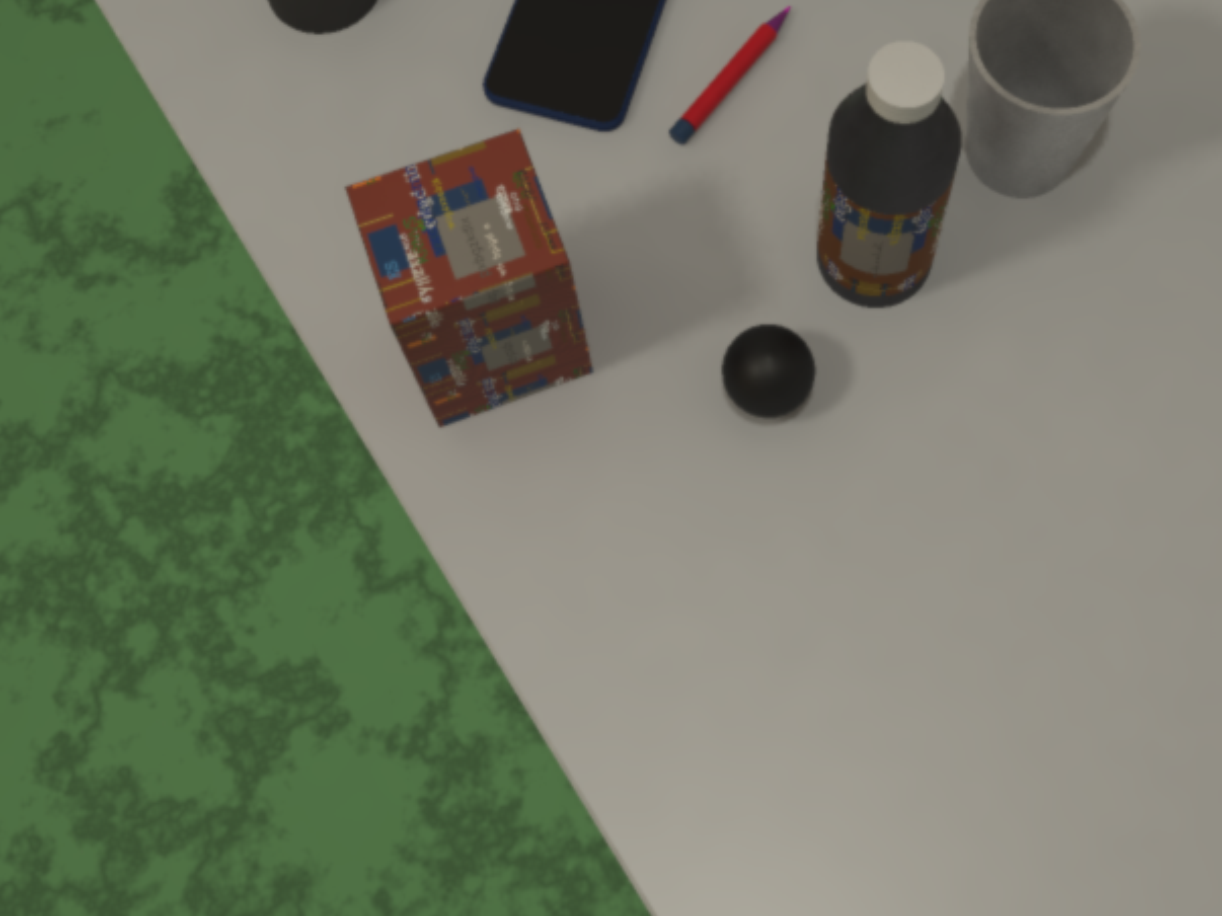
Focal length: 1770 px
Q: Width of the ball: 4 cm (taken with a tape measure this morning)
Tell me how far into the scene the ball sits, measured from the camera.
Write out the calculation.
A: True size = 4.0 cm (your figure)
Edges: (722, 370), (813, 370)
Apparent size = 813 - 722 = 91 px
Depth = focal length × true size / apparent size = 1770 × 4.0 / 91 = 77.8 cm
